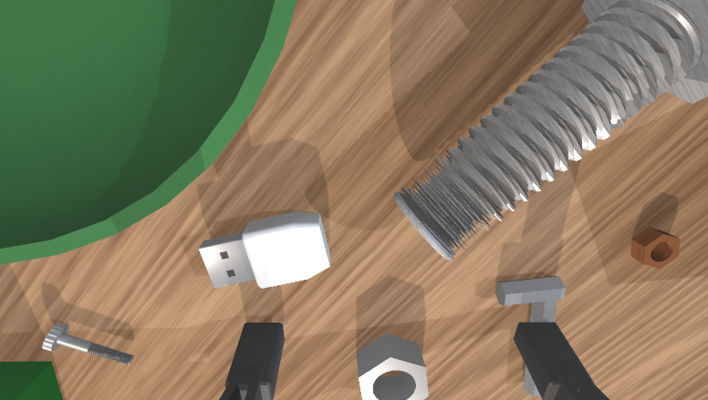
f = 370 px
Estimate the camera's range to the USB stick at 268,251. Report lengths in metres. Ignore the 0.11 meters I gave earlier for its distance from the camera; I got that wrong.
0.09 meters

